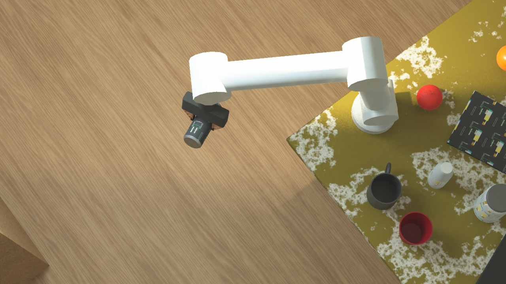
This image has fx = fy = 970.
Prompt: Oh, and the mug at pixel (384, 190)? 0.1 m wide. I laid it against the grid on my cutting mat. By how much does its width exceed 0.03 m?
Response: 0.07 m

